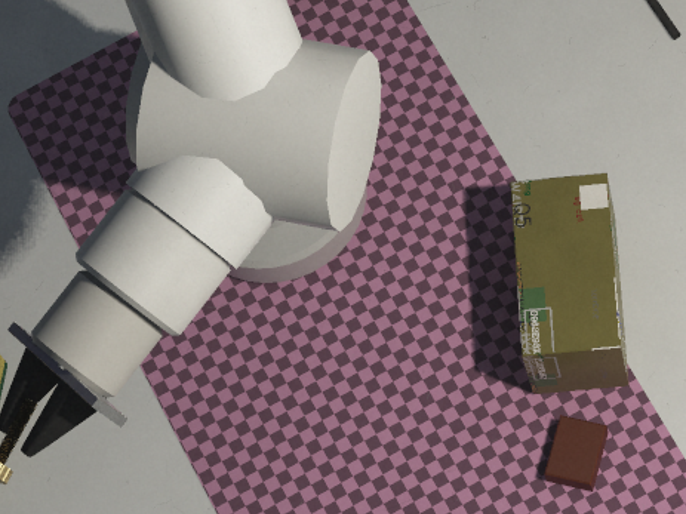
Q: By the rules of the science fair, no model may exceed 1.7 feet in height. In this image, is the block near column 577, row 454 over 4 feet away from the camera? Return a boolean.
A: true
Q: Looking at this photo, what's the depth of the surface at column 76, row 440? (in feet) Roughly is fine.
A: Somewhere near 6 feet.
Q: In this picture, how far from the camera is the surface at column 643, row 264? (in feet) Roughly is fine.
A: That's 6 feet.
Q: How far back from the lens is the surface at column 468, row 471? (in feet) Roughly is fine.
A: Looks like 6 feet.
